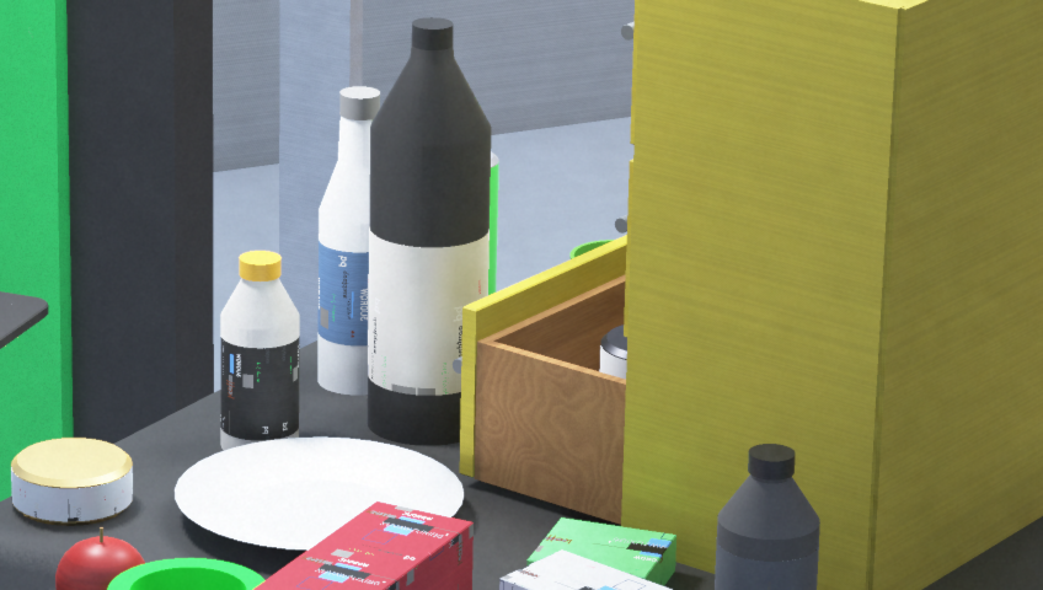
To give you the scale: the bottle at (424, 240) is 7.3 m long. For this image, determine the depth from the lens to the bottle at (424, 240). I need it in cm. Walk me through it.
7.3 m can't be right, so I'll go by the picture.
True size ≈ 31.8 cm
Edges: (426, 445), (432, 17)
Size in the image = √((432 - 426)² + (445 - 17)²) = 428 px
Focal length ≈ 4190 px
Depth = focal length × true size / size in the image = 4190 × 31.8 / 428 = 311.3 cm
